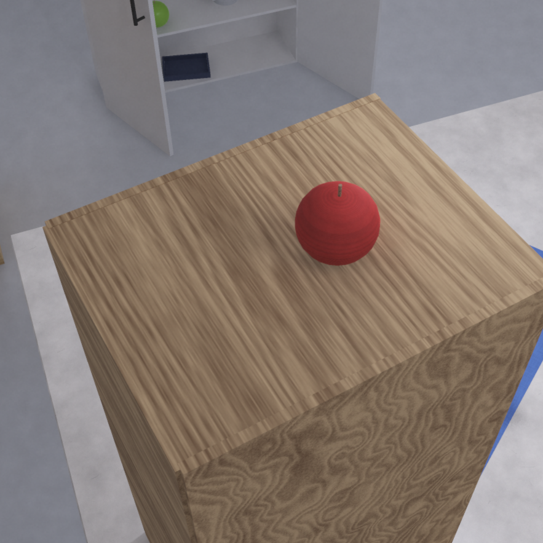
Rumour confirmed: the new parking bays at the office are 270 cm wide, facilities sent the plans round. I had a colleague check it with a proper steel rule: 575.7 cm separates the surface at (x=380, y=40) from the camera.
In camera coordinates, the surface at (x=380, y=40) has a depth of 575.7 cm.
